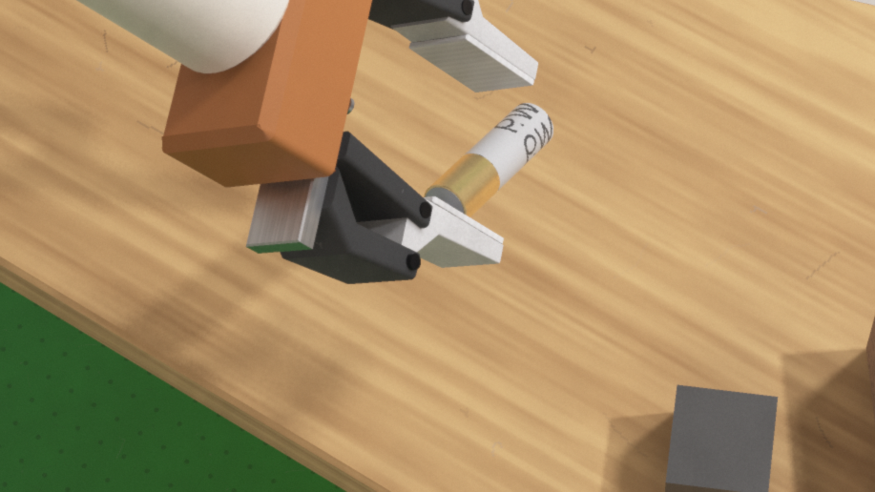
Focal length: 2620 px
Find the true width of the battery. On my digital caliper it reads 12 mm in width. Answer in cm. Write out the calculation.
Actual size ≈ 1.2 cm (given)
No estimate is needed, so the answer is 1.2 cm.
